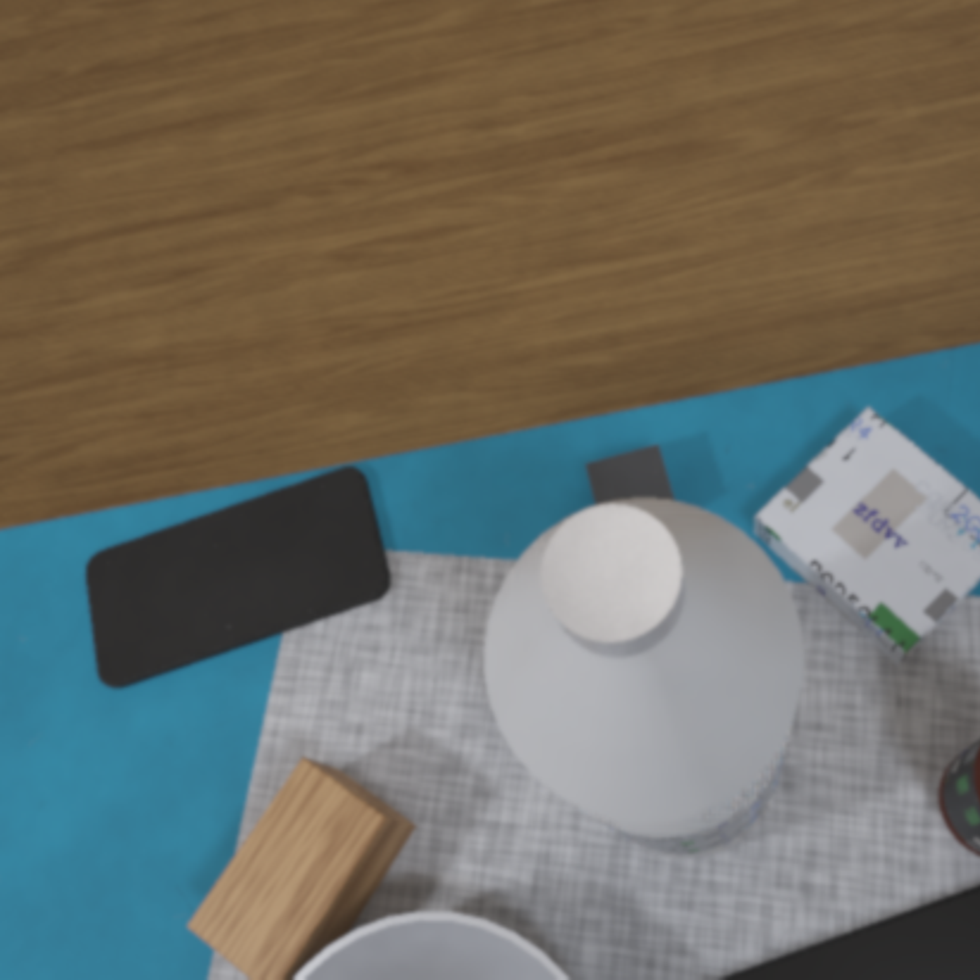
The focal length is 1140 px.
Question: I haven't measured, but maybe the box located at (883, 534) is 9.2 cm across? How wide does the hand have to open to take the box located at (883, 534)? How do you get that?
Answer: Depth ≈ 52.5 cm
Edges: (812, 462), (960, 600)
Size in pixels = √((960 - 812)² + (600 - 462)²) = 202 px
Physical size = depth · size in pixels / focal length = 52.5 · 202 / 1140 = 9.3 cm
